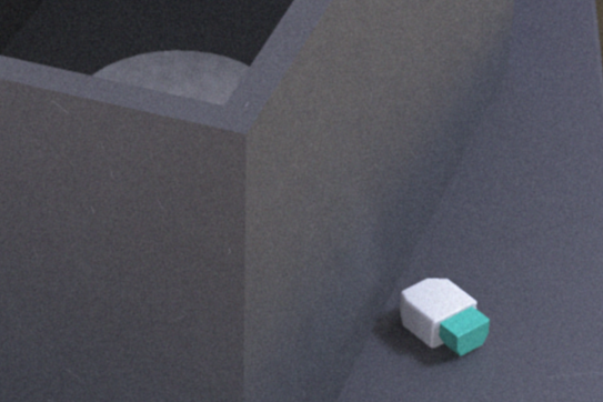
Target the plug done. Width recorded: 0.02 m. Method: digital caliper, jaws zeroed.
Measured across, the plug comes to 0.02 m.
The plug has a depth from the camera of 0.75 m.
